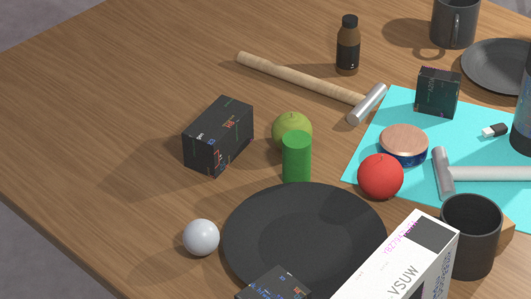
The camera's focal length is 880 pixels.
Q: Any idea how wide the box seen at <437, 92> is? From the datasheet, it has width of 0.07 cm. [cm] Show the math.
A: 0.07 cm can't be right, so I'll go by the picture.
Distance from the camera ≈ 156.4 cm
Endpoints: (416, 88), (457, 96)
Apparent span = sqrt((457 - 416)^2 + (96 - 88)^2) = 42 px
True span = distance from the camera * apparent span / focal length = 156.4 * 42 / 880 = 7.5 cm
